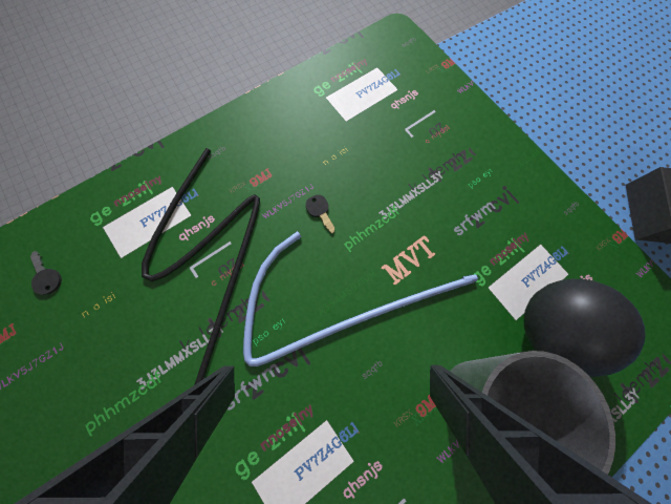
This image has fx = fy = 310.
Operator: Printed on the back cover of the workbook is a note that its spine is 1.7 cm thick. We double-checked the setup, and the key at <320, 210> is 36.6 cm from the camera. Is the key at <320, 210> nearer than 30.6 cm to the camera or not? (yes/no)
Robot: no
